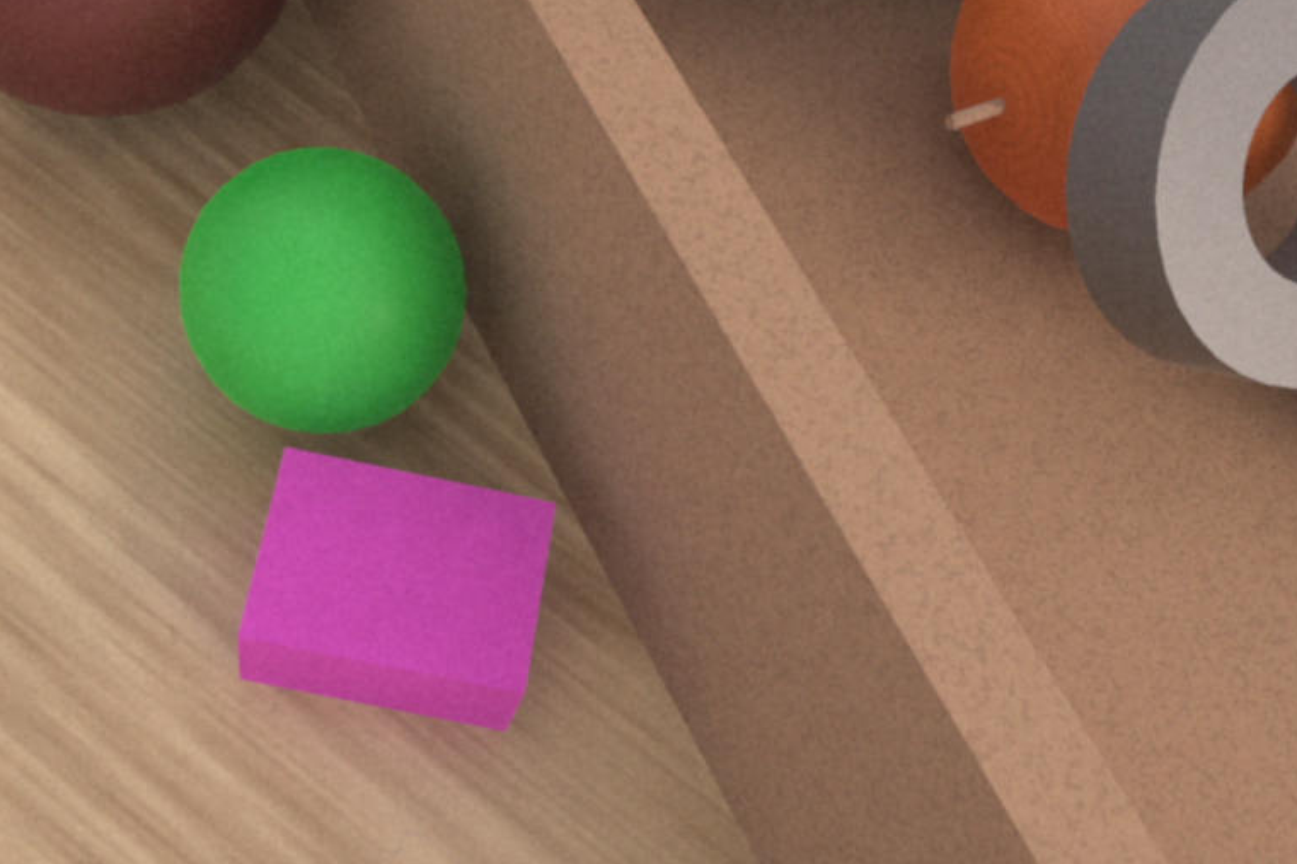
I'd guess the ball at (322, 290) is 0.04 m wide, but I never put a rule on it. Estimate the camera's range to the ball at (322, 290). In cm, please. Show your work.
Physical size ≈ 4.1 cm
Opposite edges: (220, 188), (423, 392)
Size in the image = √((423 − 220)² + (392 − 188)²) = 288 px
Focal length ≈ 1600 px
Depth = focal length × physical size / size in the image = 1600 × 4.1 / 288 = 22.8 cm
